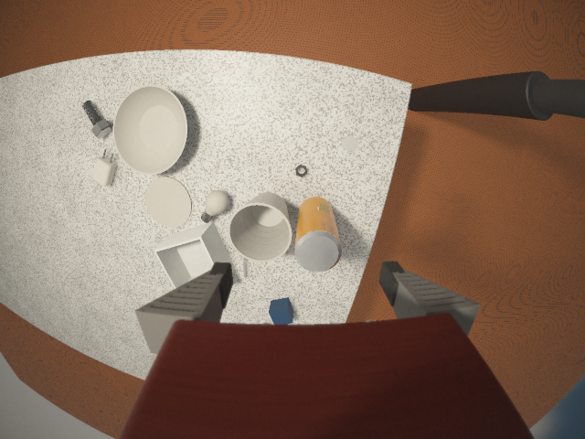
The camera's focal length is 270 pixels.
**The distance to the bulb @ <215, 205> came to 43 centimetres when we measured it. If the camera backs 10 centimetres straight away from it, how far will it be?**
It works out to 53 centimetres.

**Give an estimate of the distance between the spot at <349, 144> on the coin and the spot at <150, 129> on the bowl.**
Straight line: 34.5 centimetres.

